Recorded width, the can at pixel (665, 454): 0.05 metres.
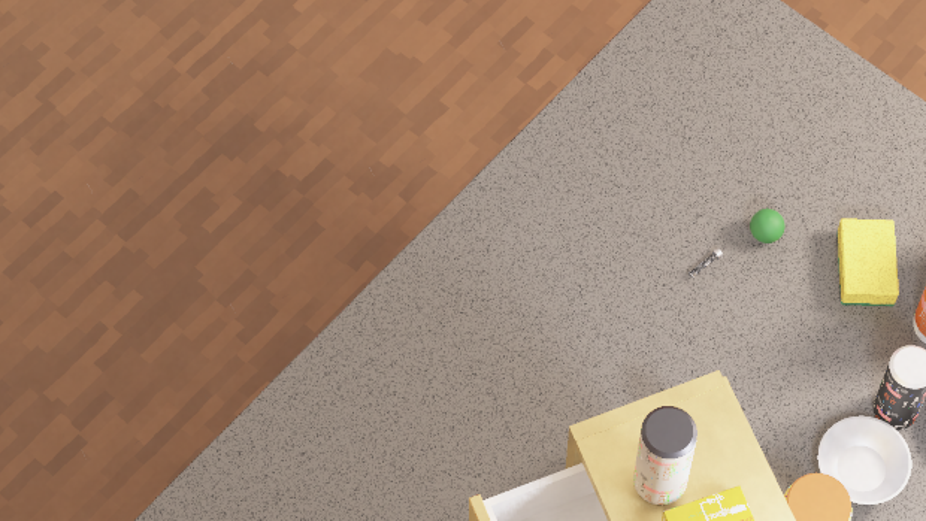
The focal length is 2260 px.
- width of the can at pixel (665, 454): 0.05 metres.
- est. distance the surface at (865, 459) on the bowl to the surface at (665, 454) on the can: 0.62 metres.
